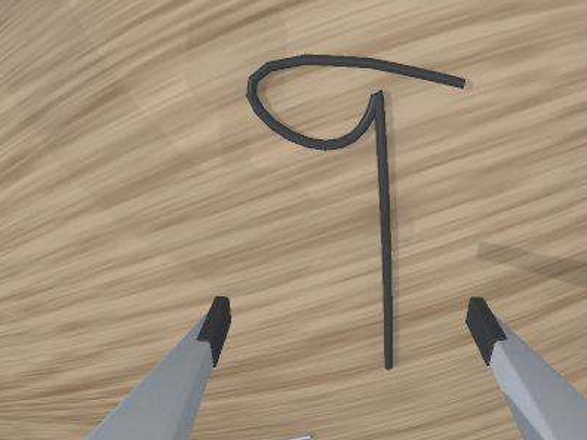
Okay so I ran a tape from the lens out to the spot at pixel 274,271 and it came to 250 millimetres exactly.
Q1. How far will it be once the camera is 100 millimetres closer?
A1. That would be 150 millimetres.

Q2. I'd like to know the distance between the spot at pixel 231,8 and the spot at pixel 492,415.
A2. It comes to 331 millimetres.

